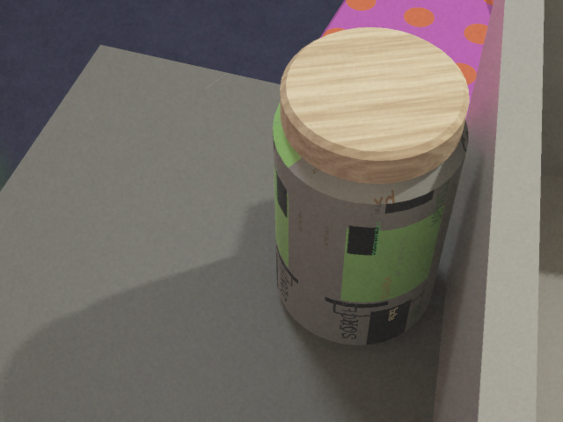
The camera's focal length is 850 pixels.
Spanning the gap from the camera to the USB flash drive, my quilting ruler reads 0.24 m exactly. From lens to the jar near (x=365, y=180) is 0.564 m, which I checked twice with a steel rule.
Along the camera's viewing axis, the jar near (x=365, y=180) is 0.564 m out.
